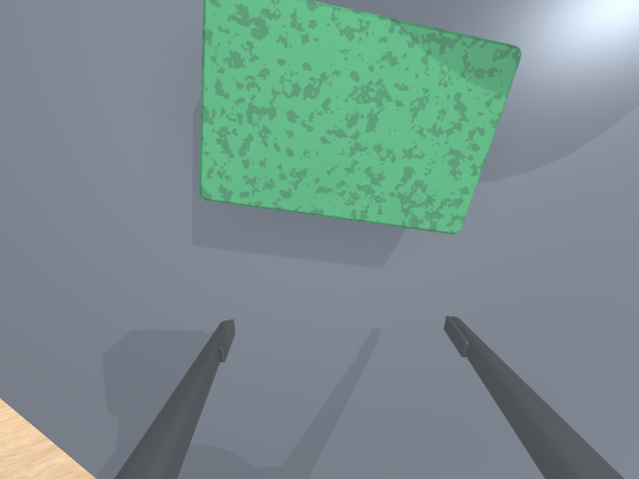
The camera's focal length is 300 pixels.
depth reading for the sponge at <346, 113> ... 8.9 cm
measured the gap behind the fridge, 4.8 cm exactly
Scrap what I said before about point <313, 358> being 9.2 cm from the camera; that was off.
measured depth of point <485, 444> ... 20.5 cm
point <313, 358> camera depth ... 16.9 cm
